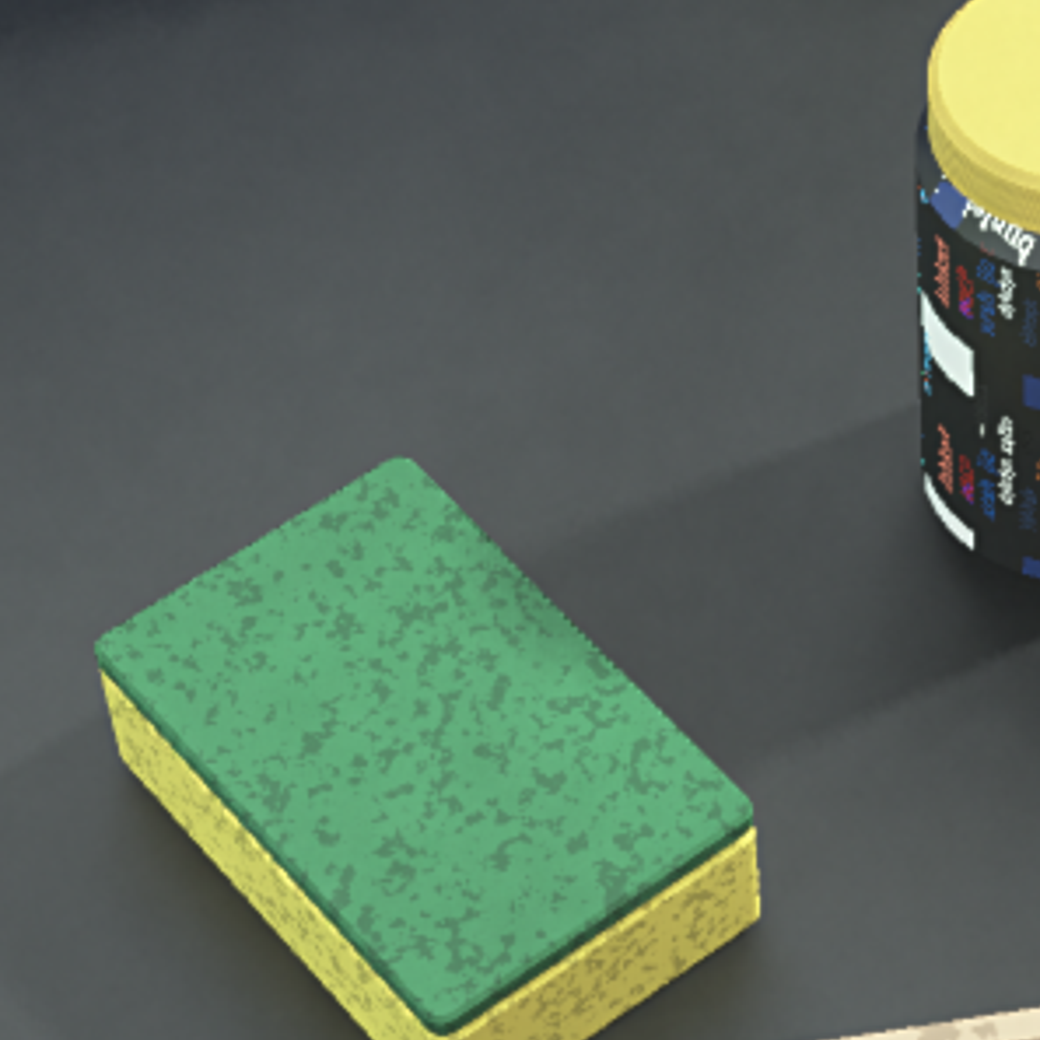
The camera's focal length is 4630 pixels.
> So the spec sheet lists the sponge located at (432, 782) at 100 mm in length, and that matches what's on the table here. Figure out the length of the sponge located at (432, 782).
That's given as 100 mm.
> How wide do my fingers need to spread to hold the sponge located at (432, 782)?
66 mm wide.
